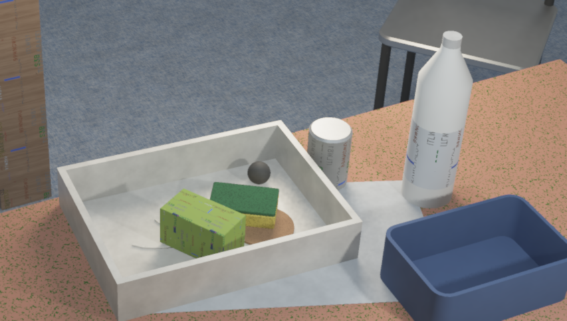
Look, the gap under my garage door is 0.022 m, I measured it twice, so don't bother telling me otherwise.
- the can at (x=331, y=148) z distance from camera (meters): 2
